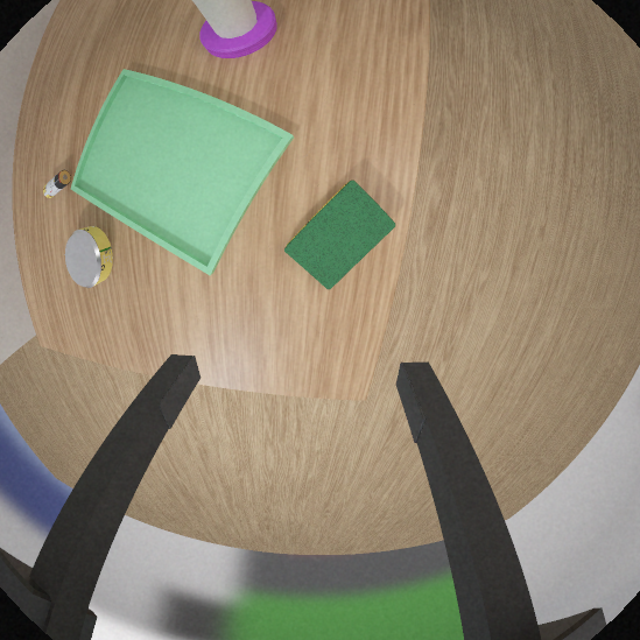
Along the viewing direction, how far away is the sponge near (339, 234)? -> 10.1 inches
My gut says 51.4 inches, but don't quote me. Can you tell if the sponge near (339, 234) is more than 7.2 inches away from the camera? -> yes
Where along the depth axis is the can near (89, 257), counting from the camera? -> 9.5 inches
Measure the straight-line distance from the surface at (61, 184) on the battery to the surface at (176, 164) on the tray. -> 8.2 inches
